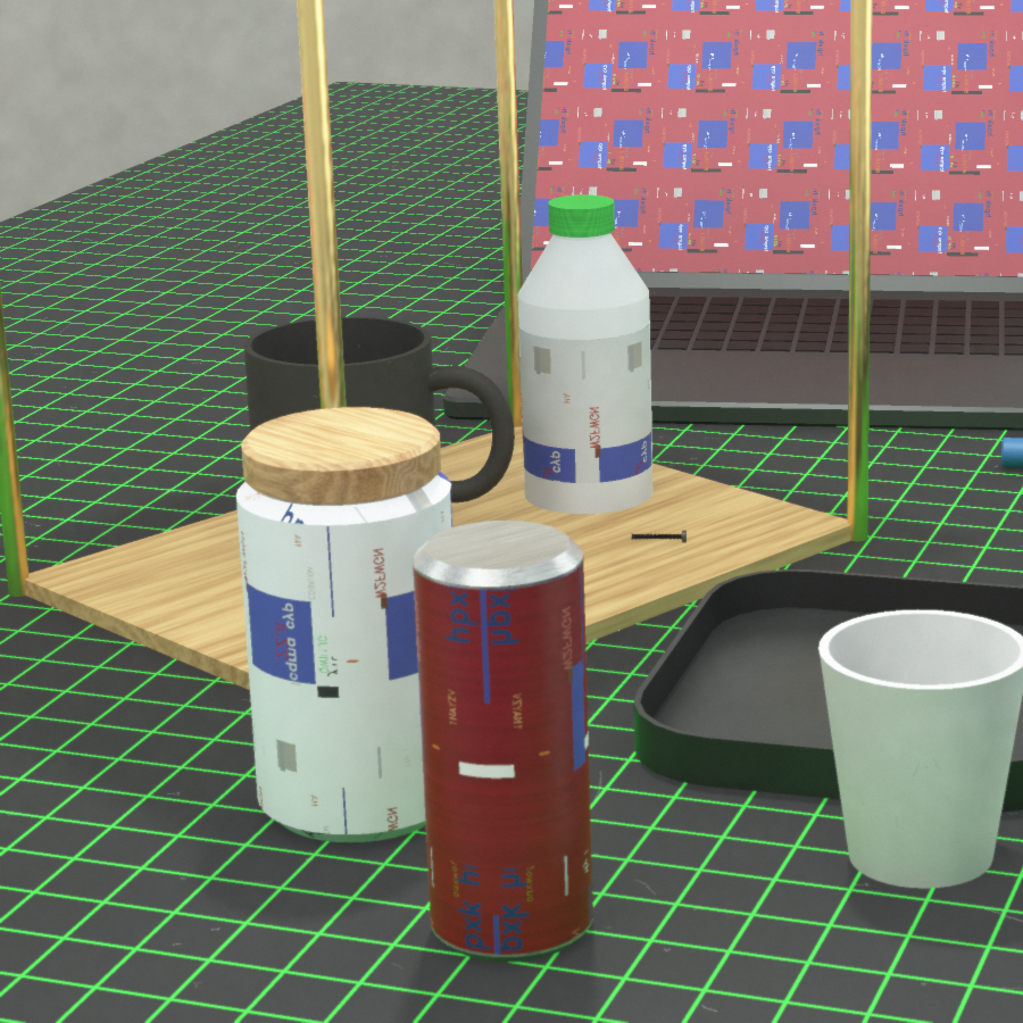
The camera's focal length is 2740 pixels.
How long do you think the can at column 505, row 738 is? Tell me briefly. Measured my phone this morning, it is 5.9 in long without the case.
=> 5.5 in or so.
